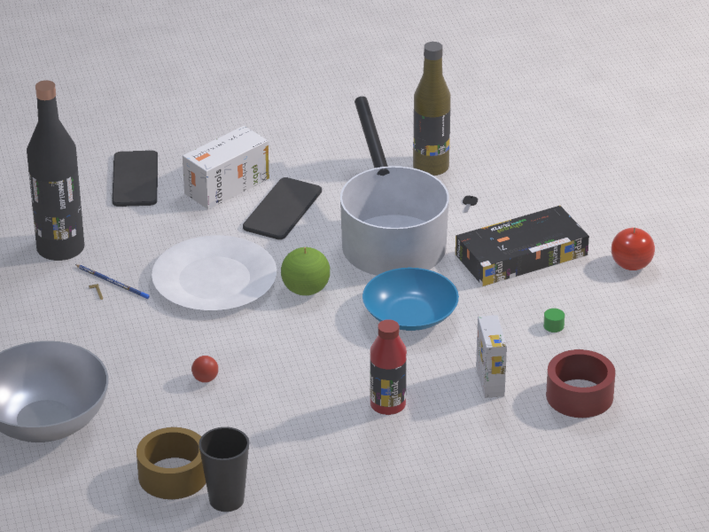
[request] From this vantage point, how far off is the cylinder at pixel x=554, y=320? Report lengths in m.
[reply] 3.61 metres
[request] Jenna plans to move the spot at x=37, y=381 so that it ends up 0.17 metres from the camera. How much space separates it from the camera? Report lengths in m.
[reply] 3.51 metres
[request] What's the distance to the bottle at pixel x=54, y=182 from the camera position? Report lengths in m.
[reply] 3.69 metres
